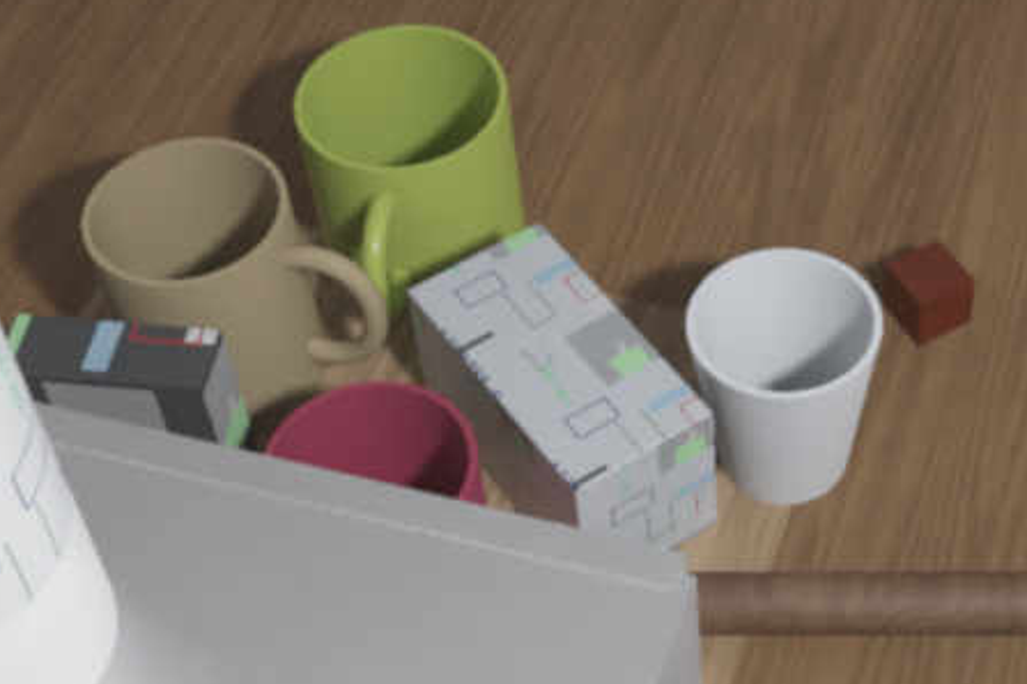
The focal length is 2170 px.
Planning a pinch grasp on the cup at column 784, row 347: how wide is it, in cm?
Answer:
My estimate is 7.3 cm.
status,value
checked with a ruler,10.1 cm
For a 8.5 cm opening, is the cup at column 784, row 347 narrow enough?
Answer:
no
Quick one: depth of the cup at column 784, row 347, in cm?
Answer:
Depth: 123.7 cm.
